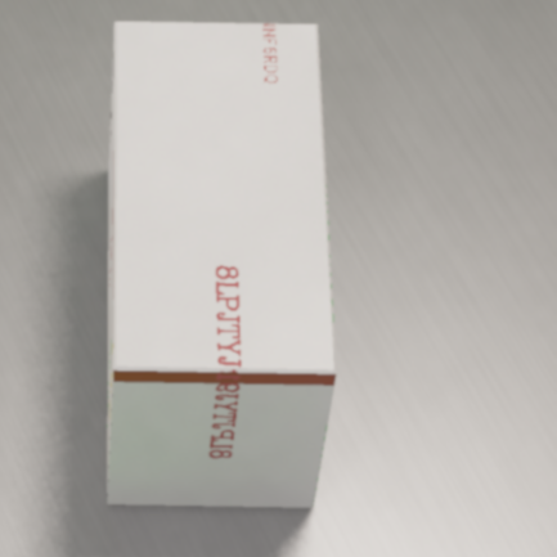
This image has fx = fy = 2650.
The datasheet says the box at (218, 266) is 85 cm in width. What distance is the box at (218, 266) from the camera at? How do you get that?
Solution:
85 cm can't be right, so I'll go by the picture.
Actual size ≈ 6.2 cm
Opposite edges: (108, 264), (329, 265)
Size in pixels = √((329 - 108)² + (265 - 264)²) = 221 px
Depth = focal length × actual size / size in pixels = 2650 × 6.2 / 221 = 74.3 cm
